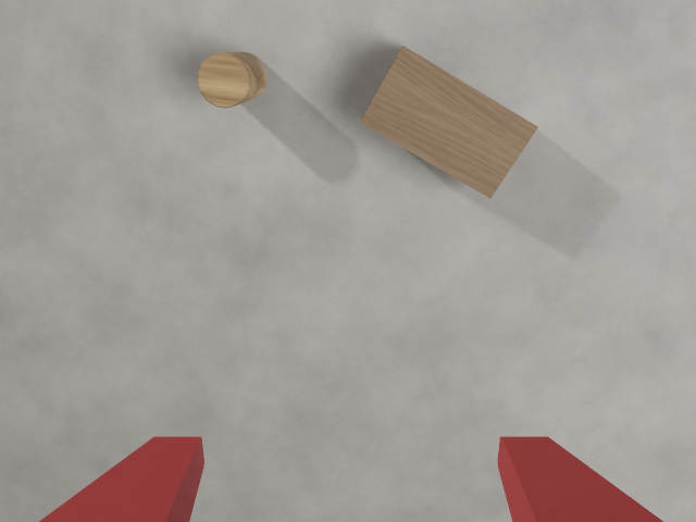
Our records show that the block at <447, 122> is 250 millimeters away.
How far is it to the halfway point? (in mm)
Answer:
125 millimeters
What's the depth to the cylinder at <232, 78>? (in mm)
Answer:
247 millimeters
